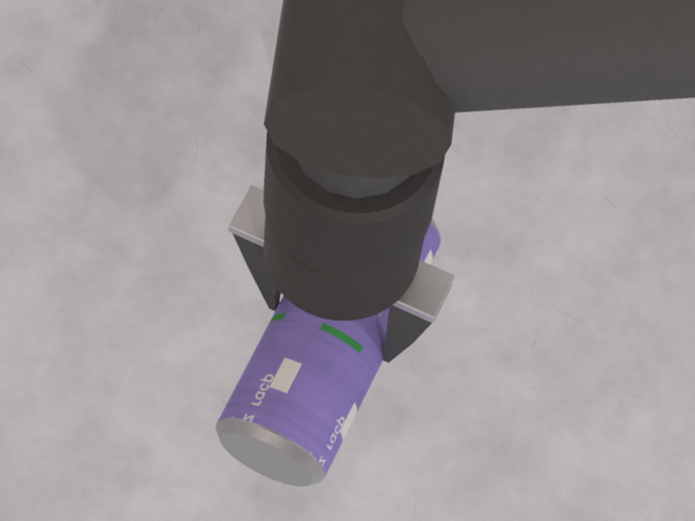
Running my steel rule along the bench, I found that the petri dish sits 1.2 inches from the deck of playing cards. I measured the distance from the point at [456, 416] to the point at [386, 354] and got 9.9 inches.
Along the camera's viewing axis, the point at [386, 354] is 29.8 inches out.
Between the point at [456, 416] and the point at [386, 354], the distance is 9.9 inches.
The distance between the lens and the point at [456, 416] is 39.5 inches.
